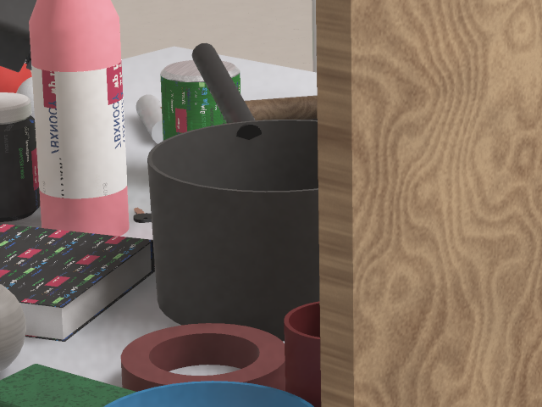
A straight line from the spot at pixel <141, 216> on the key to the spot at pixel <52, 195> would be 3.8 in long.
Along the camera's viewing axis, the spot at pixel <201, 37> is 233.2 in out.
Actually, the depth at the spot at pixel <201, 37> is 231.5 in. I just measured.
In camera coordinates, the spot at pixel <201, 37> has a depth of 231.5 in.
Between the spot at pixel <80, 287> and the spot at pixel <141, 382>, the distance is 7 in.
